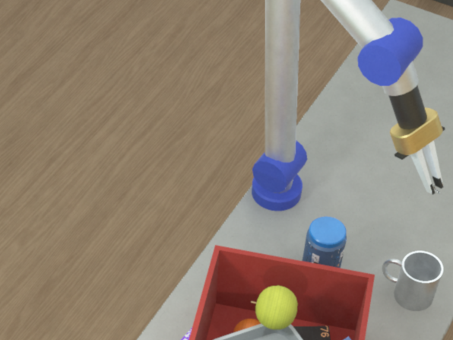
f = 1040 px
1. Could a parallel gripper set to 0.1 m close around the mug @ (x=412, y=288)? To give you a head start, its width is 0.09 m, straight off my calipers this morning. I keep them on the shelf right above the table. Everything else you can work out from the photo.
Yes.
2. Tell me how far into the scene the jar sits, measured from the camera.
About 1.96 m.
